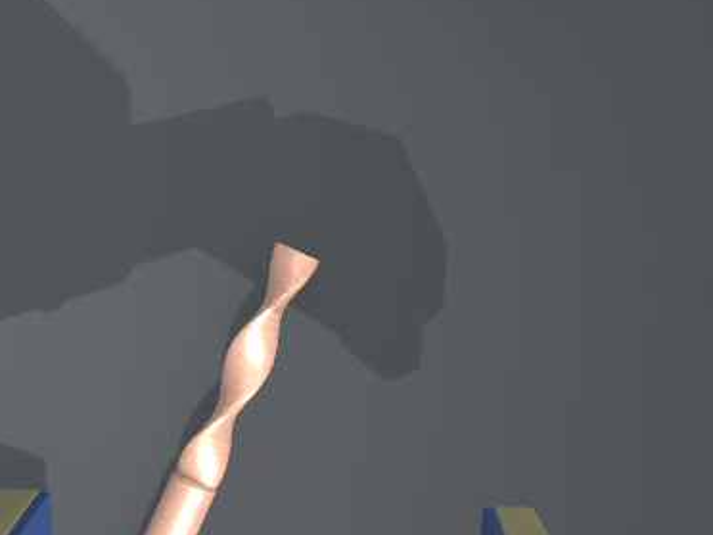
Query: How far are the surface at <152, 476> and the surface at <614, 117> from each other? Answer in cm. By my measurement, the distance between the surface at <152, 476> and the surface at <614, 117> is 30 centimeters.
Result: 30 centimeters
